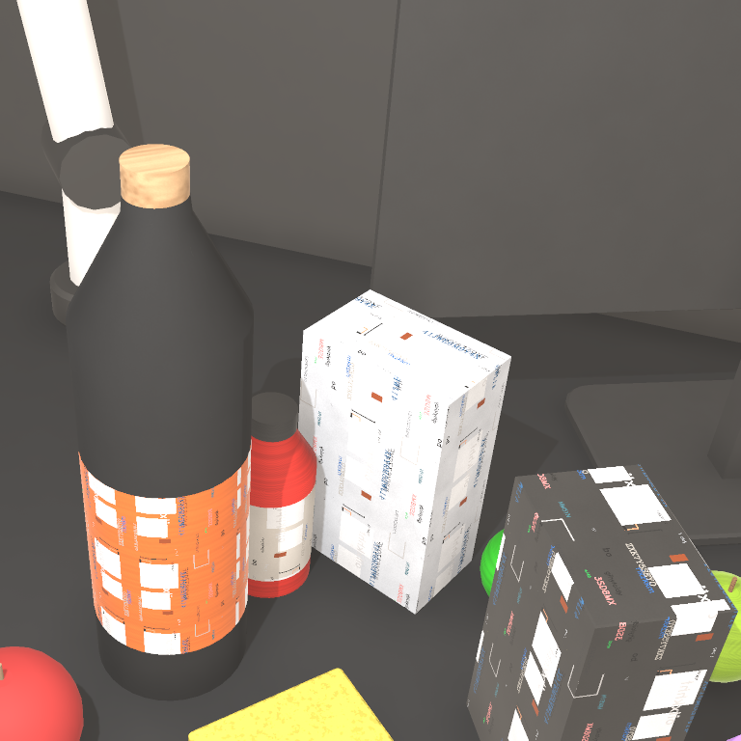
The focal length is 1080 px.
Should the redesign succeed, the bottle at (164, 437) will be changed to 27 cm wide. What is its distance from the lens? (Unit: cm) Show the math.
Physical size: about 8.4 cm
Edge pixels: (76, 422), (251, 422)
Size in pixels = 251 - 76 = 175 px
Depth = focal length * physical size / size in pixels = 1080 * 8.4 / 175 = 51.8 cm
